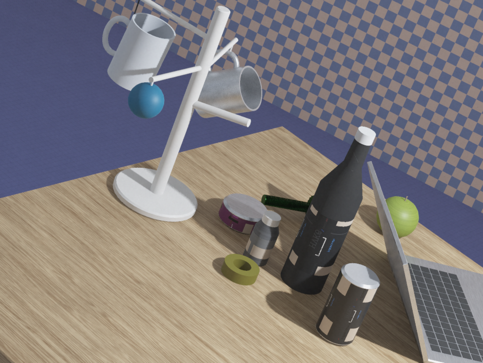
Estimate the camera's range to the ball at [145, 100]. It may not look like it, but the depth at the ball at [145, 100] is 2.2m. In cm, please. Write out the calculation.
Distance = 220.0 cm (as stated)
So the depth is 220.0 cm.
